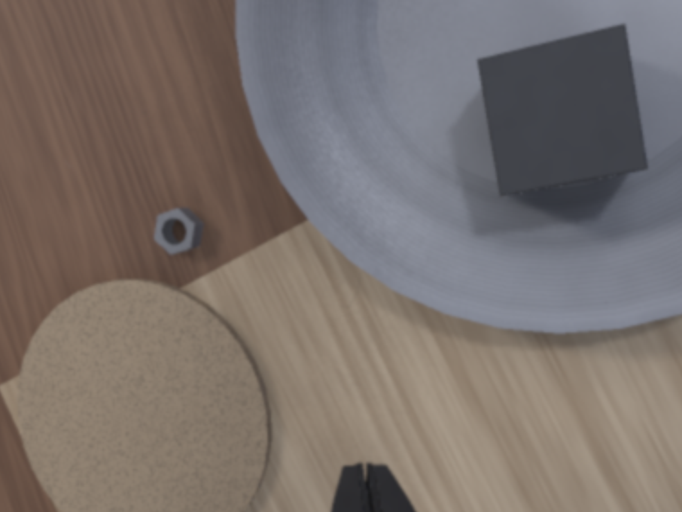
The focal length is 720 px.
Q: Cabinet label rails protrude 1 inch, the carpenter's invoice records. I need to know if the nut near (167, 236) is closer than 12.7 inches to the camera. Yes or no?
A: yes
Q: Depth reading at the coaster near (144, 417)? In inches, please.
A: 9.2
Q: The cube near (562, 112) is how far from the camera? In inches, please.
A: 6.3
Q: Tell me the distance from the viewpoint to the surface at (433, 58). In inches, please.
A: 7.9
